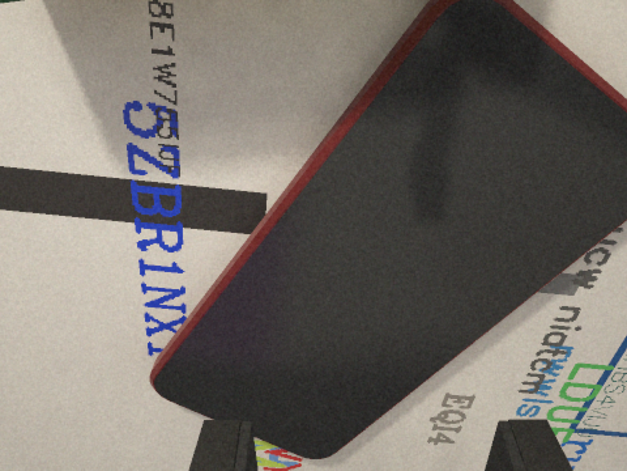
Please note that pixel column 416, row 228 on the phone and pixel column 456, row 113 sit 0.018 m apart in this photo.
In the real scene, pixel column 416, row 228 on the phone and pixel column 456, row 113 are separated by 0.018 m, point to point.
